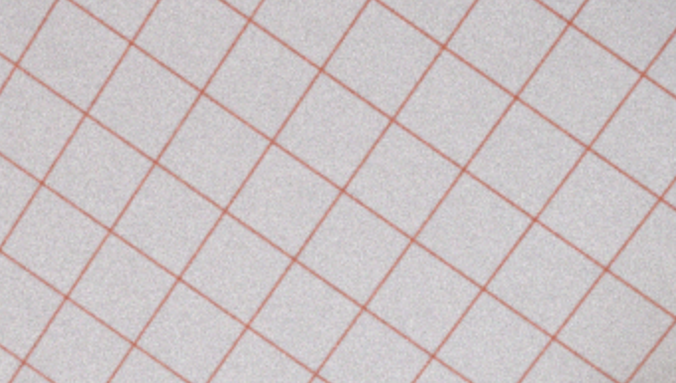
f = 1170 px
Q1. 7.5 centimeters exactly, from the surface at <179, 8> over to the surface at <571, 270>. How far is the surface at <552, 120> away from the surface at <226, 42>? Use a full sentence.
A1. The vector from the surface at <552, 120> to the surface at <226, 42> has a length of 5.3 centimeters.

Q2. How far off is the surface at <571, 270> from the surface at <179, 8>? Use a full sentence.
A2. Between the surface at <179, 8> and the surface at <571, 270>, the distance is 7.5 centimeters.

